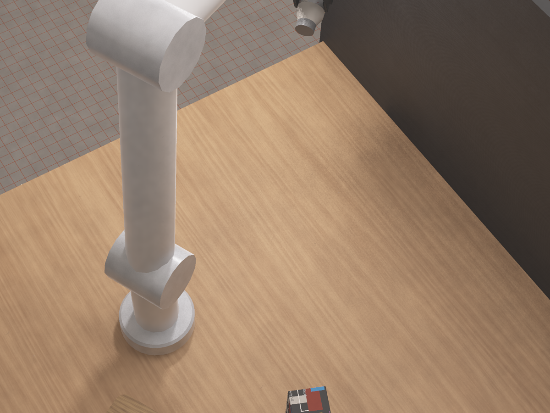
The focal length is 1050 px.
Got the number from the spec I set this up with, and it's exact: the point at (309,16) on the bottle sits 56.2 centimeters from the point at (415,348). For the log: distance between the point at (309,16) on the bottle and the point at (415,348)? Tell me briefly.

Based on your figure, 56.2 centimeters.

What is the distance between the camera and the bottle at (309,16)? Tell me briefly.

Depth: 160.7 centimeters.

